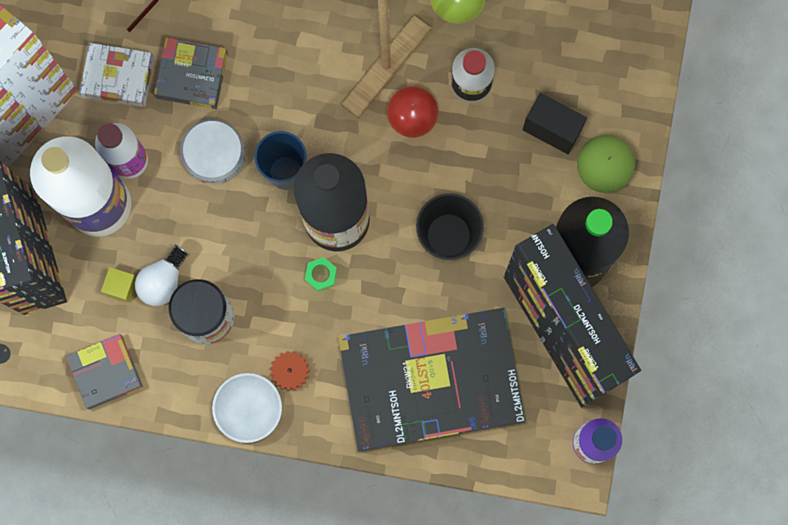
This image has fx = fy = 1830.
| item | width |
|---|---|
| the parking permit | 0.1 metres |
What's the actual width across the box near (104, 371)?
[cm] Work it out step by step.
Depth ≈ 240.6 cm
Opposite edges: (76, 382), (132, 360)
Apparent size = √((132 - 76)² + (382 - 360)²) = 60 px
Real size = depth · apparent size / focal length = 240.6 · 60 / 1830 = 7.9 cm
